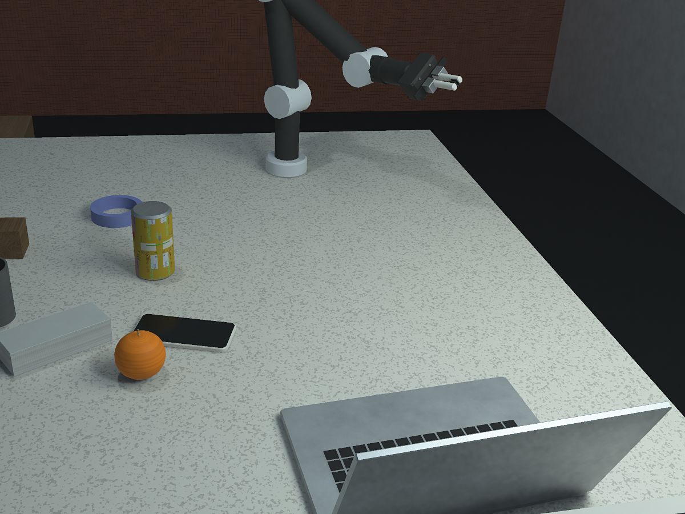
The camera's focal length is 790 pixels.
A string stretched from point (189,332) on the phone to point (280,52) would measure 71 cm.
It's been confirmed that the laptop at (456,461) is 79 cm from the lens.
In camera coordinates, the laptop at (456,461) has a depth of 79 cm.
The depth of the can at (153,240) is 134 cm.
